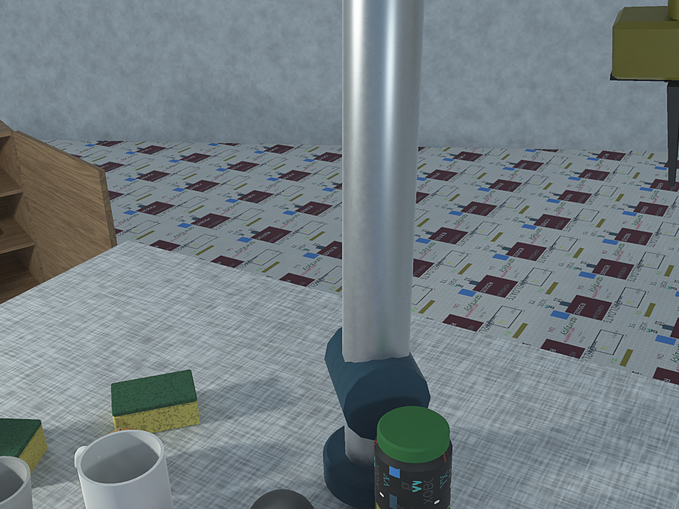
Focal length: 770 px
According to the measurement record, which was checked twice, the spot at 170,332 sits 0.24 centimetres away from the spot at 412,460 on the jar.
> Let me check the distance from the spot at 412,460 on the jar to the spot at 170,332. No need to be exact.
I think there's been a mix-up: it looks like 53 centimetres, not 0.24 centimetres.
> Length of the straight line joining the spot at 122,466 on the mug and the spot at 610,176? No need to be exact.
311 centimetres.
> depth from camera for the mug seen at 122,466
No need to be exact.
72 centimetres.
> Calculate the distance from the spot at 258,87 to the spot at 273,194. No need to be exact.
82 centimetres.
